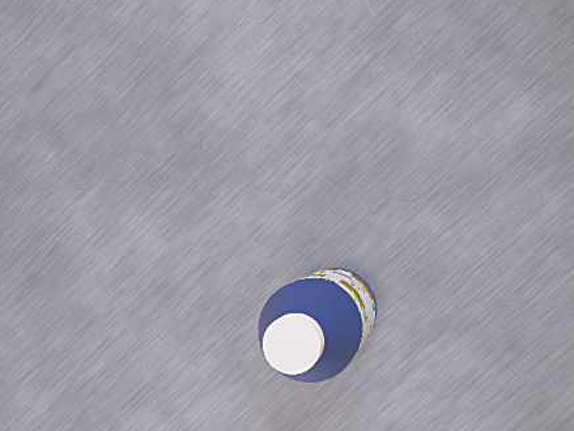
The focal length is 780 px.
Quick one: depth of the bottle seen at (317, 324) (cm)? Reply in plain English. It's about 40.5 centimetres away.
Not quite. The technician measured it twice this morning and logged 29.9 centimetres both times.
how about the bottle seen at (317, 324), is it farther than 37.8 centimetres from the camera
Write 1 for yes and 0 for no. 0
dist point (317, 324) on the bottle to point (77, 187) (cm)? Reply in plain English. Straight line: 20.1 centimetres.
